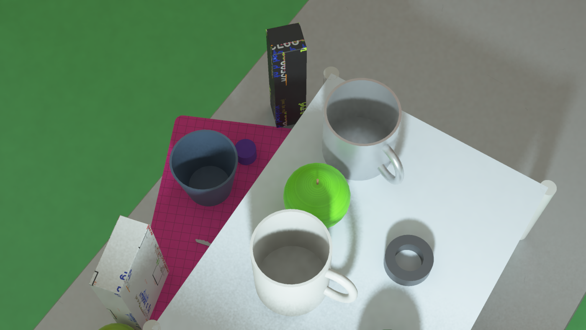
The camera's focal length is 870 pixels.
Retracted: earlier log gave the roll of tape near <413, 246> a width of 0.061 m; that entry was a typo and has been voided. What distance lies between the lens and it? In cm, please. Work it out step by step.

True size: about 5.5 cm
Endpoints: (385, 251), (431, 269)
Size in the image = sqrt((431 - 385)^2 + (269 - 251)^2) = 49 px
Depth = focal length * true size / size in the image = 870 * 5.5 / 49 = 97.7 cm
